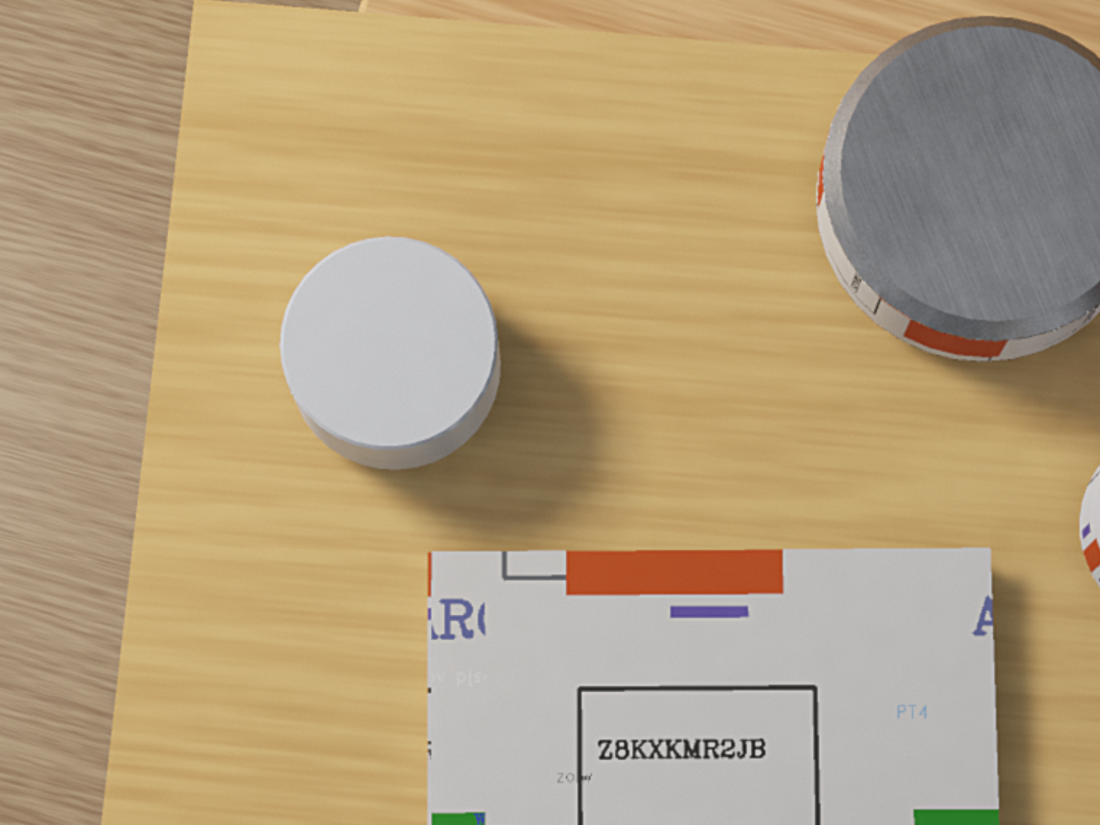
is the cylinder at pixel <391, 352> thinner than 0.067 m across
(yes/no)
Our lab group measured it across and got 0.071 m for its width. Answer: No
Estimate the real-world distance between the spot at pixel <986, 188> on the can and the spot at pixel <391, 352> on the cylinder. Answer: 0.204 m
